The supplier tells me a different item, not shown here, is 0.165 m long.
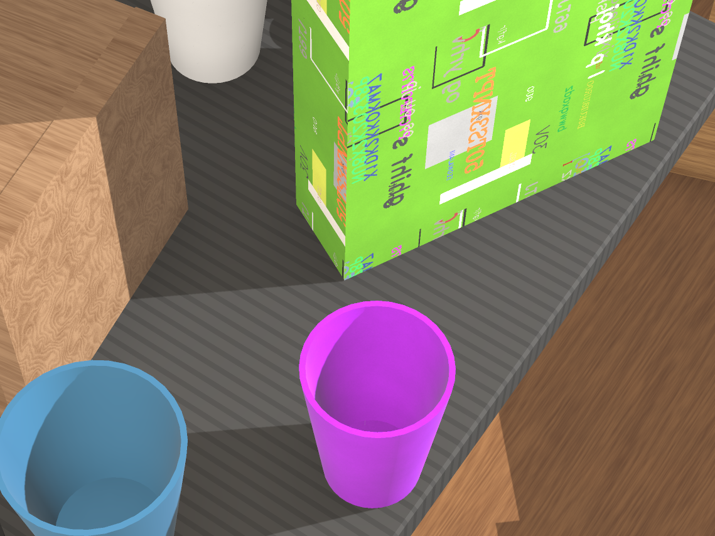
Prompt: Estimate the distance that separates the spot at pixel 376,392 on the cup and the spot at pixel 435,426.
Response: Approximately 0.073 m

